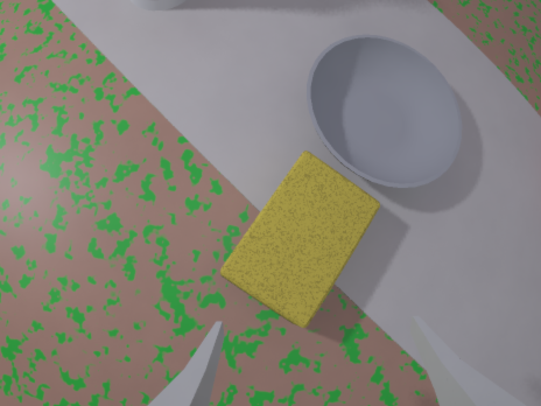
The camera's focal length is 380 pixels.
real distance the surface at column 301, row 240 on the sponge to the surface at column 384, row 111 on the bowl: 13.5 centimeters
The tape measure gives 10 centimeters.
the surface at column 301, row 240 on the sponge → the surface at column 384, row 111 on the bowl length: 10 centimeters
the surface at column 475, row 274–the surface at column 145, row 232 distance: 18.9 centimeters
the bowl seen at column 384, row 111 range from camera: 21.6 centimeters
